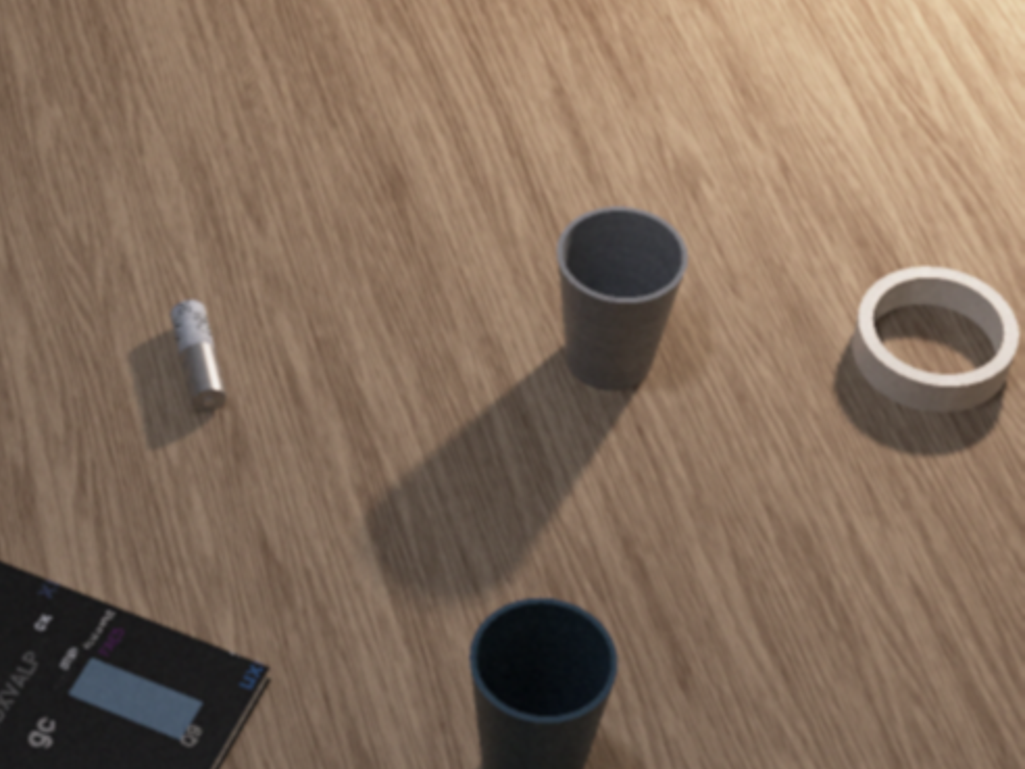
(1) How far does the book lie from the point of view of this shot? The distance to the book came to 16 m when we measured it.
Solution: I think there's been a mix-up: it looks like 1.22 m, not 16 m.
